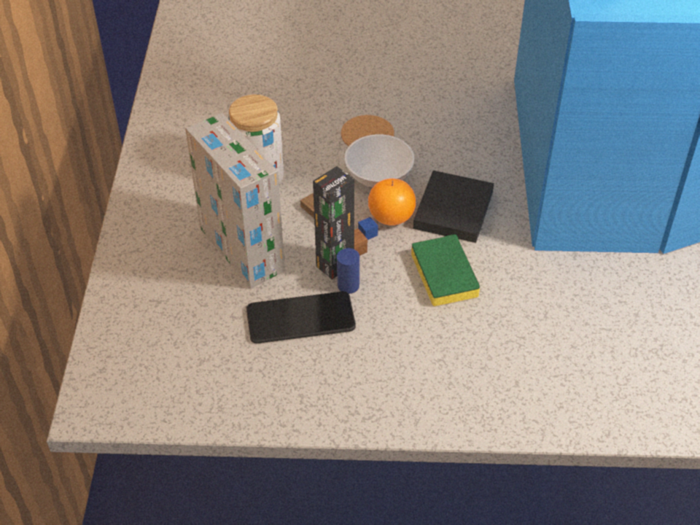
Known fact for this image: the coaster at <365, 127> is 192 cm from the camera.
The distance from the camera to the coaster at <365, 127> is 192 cm.
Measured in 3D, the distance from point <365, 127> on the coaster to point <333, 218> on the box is 37 cm.
